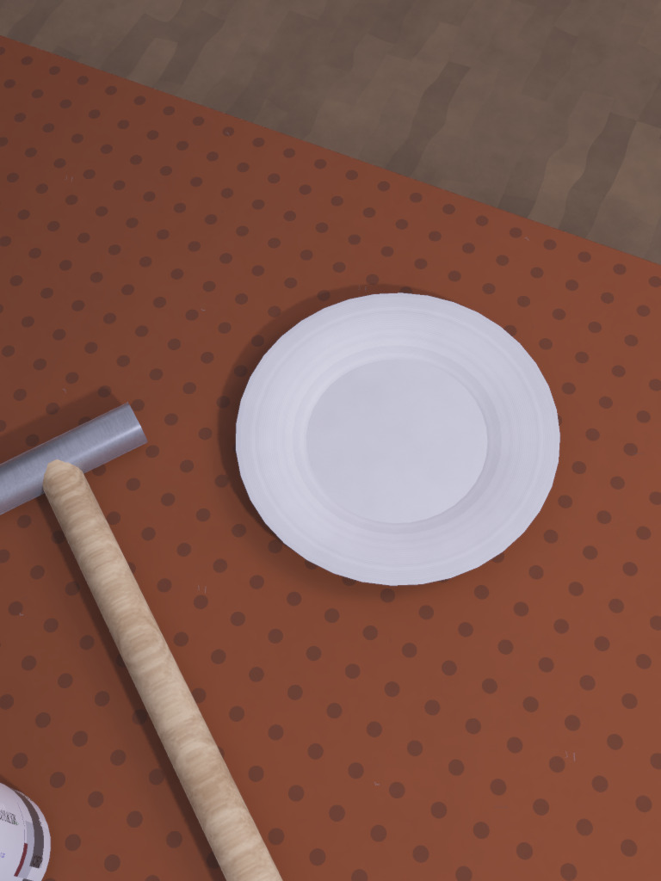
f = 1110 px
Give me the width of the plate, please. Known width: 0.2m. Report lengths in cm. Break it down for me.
Actual size ≈ 20.0 cm (from the question)
So the width is 20.0 cm.
